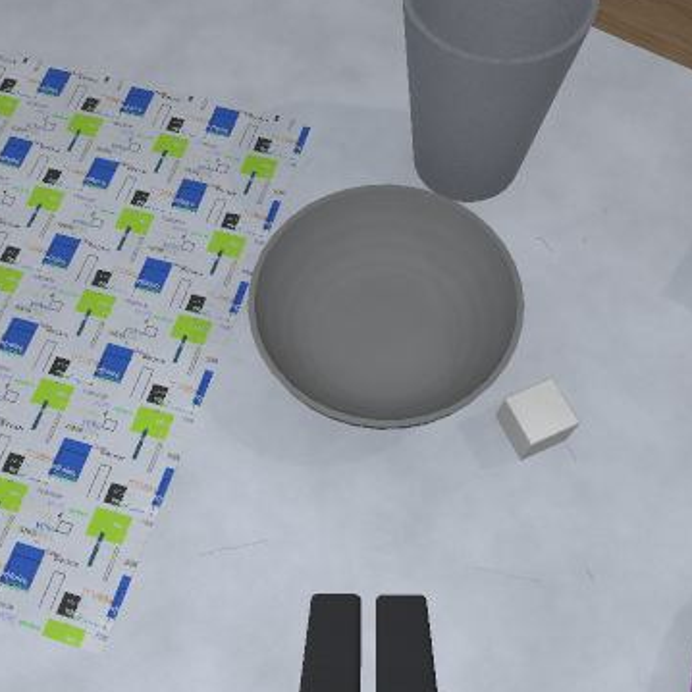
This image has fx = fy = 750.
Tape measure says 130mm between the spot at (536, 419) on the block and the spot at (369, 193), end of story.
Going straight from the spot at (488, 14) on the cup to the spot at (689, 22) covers 1095mm.
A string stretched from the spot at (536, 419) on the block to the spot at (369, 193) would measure 130mm.
